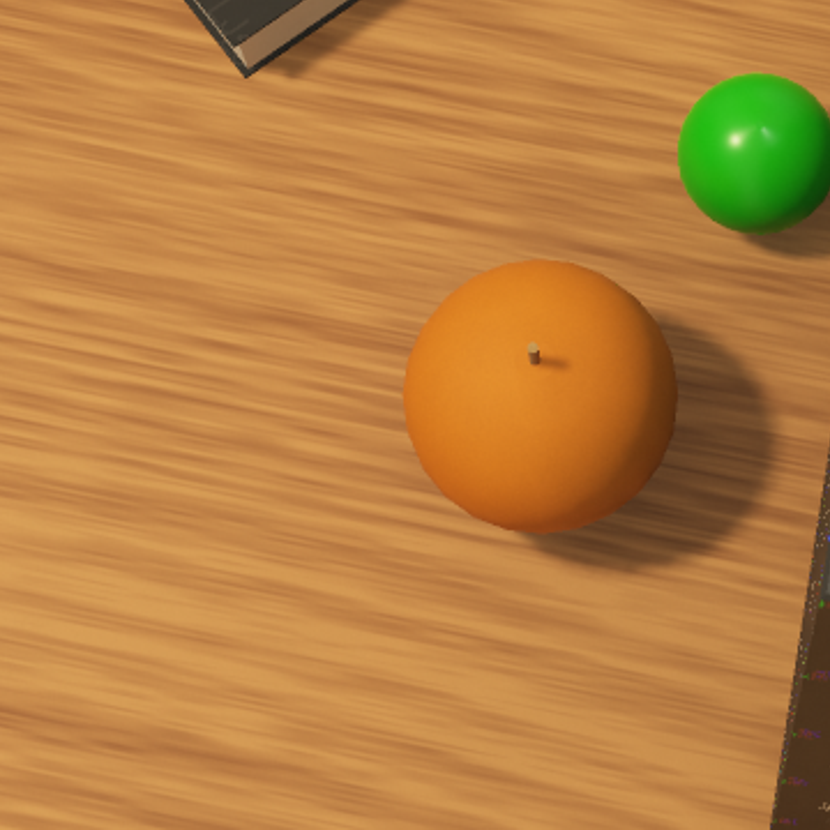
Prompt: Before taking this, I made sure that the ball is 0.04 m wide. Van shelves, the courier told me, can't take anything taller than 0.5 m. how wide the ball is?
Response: That's given as 0.04 m.

